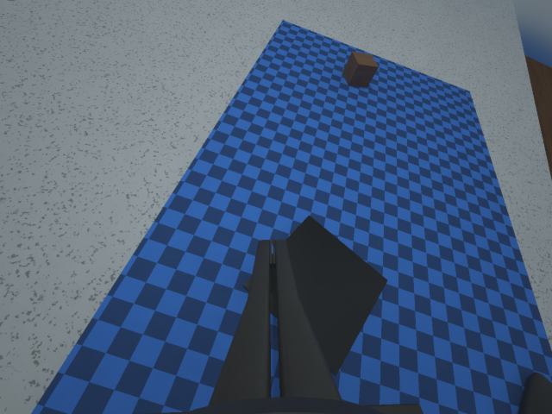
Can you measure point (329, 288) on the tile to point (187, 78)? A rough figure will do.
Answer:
0.24 meters
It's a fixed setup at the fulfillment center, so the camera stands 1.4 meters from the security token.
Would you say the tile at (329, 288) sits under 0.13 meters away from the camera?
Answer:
nope
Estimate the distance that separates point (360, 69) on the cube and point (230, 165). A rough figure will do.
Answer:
0.2 meters
